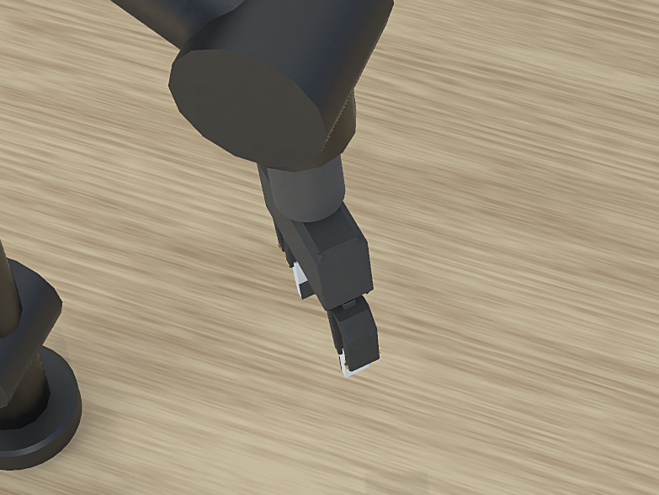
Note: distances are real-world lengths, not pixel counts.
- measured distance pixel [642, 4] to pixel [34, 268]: 72cm
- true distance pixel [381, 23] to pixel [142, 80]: 86.5cm
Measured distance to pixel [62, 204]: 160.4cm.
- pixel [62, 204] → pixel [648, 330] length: 59.3cm
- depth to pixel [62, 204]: 160.4cm
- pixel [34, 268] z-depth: 156.2cm
